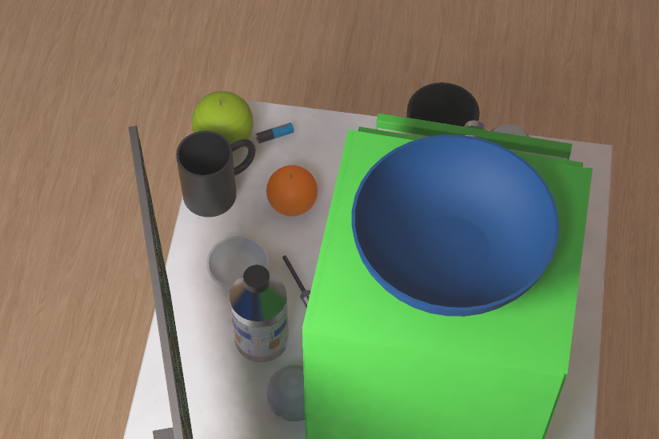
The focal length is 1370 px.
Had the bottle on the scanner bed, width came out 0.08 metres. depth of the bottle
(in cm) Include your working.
Physical size ≈ 8.0 cm (from the question)
Edges: (231, 315), (287, 311)
Apparent size = √((287 - 231)² + (315 - 311)²) = 56 px
Distance = focal length · physical size / apparent size = 1370 · 8.0 / 56 = 195.7 cm
